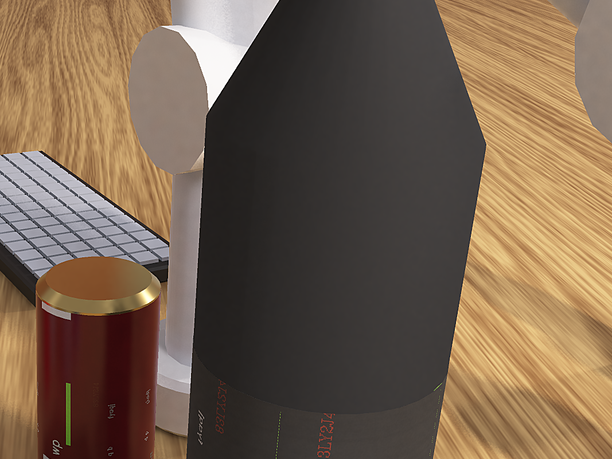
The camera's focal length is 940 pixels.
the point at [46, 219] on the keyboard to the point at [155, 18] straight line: 111 cm
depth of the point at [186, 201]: 51 cm
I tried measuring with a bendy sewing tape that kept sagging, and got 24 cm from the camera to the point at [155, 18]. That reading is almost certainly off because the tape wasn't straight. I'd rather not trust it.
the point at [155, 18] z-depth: 181 cm
